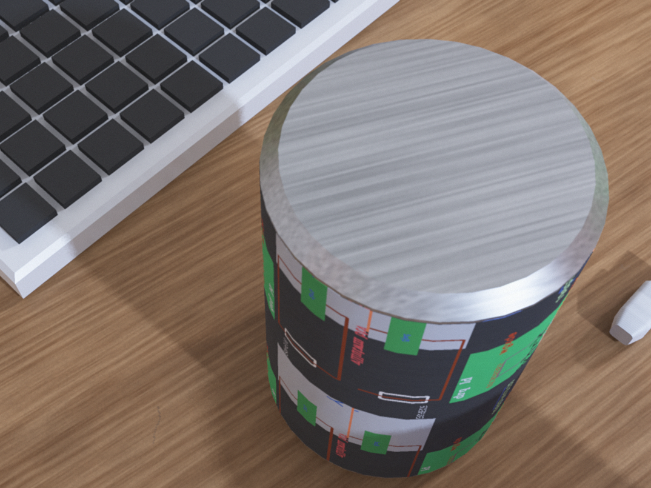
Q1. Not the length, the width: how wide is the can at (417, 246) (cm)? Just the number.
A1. 7.3

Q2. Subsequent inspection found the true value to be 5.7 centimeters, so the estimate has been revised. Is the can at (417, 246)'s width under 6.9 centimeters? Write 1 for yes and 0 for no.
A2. 1

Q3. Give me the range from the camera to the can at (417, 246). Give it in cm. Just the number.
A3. 13.5

